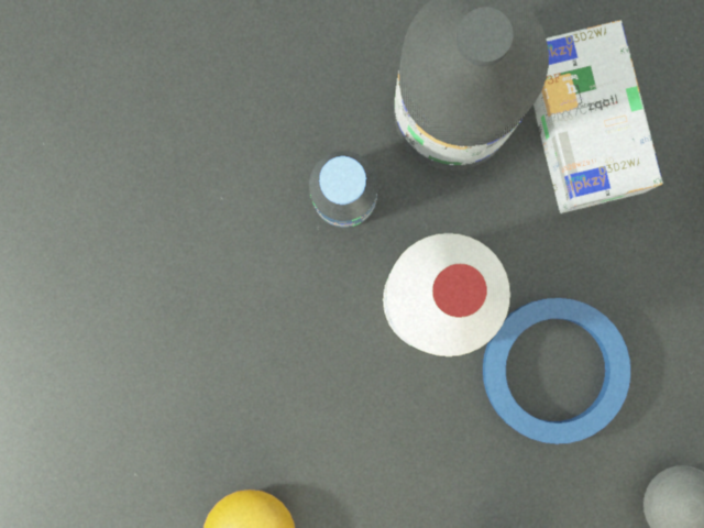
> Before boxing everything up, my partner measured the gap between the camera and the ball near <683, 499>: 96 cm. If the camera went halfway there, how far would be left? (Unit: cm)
48
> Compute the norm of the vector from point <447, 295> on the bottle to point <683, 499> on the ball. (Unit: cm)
28.9
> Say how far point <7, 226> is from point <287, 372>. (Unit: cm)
20.3
